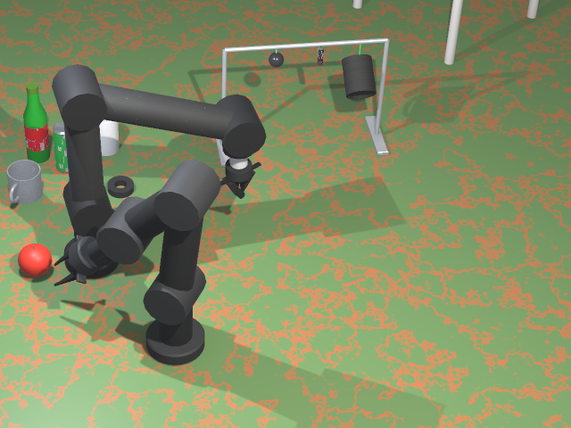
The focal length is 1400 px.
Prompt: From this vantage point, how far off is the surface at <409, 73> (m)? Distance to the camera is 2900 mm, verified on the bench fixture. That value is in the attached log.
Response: 2.9m.

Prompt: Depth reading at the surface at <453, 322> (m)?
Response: 2.37m.

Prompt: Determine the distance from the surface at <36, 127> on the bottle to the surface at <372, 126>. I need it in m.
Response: 0.65m.

